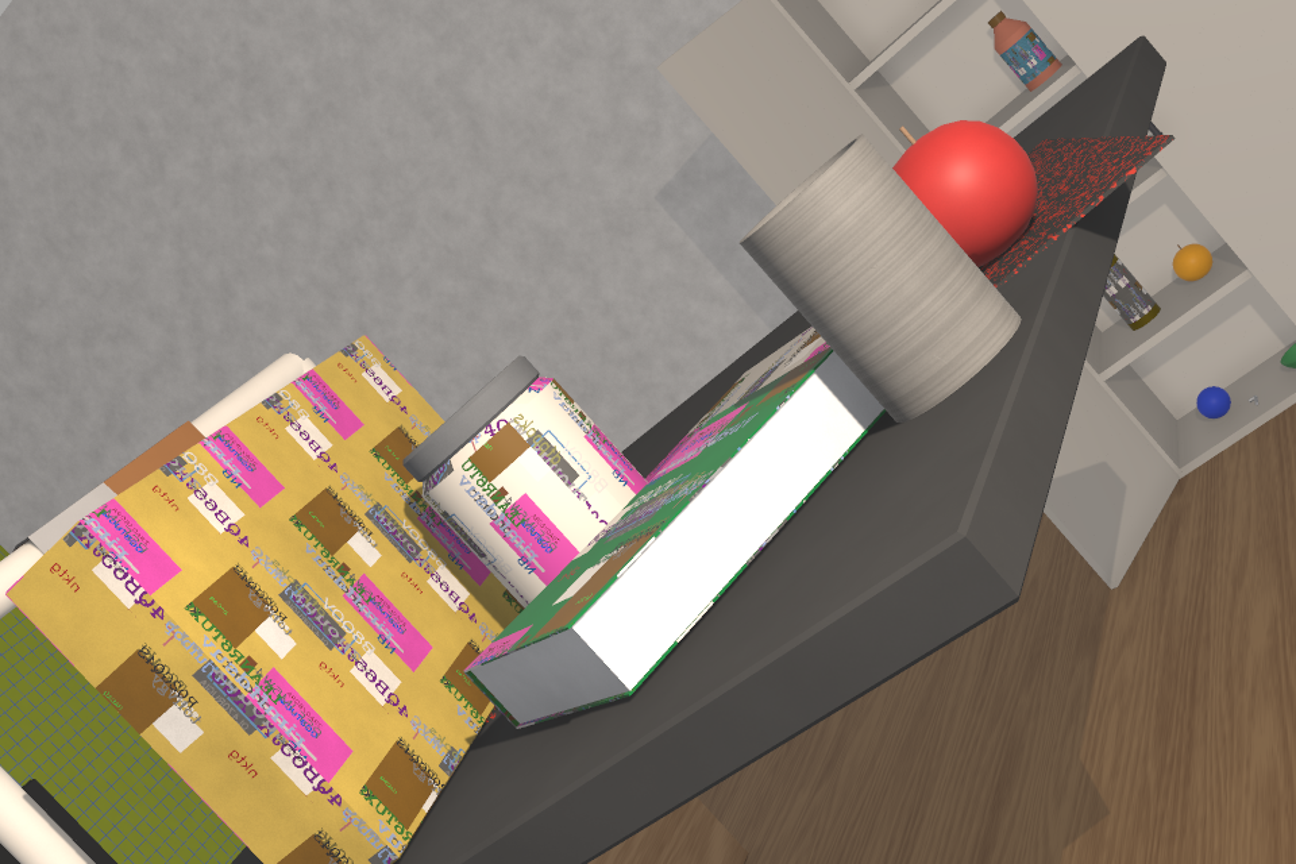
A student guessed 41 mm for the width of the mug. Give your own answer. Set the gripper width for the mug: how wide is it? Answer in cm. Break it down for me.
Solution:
Depth ≈ 62.9 cm
Opposite edges: (821, 337), (944, 229)
Size in the image = sqrt((944 - 821)^2 + (337 - 229)^2) = 164 px
Focal length ≈ 1590 px
Real size = depth * size in the image / focal length = 62.9 * 164 / 1590 = 6.5 cm
